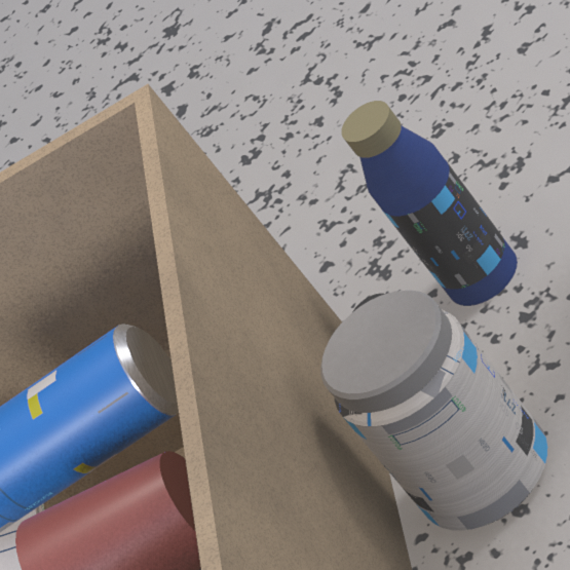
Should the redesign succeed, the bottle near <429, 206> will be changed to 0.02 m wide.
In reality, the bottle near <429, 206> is 0.04 m wide.
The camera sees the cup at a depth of 1.26 m.
